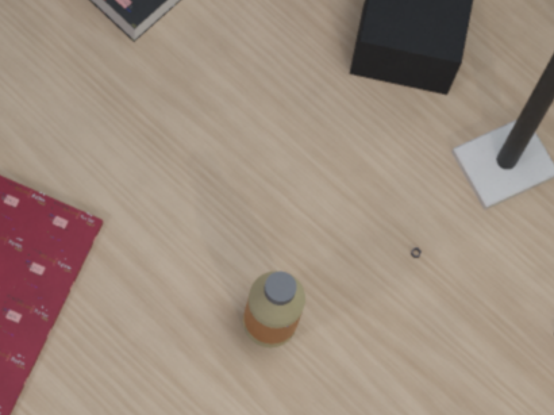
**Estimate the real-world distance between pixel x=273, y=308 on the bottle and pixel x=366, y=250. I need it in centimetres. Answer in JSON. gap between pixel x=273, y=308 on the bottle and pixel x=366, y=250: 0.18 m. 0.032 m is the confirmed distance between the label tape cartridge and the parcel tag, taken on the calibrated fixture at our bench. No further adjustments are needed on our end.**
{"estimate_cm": 18}

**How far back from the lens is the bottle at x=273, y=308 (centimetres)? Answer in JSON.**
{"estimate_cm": 196}

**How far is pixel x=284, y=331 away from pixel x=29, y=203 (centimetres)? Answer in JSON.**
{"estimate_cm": 31}

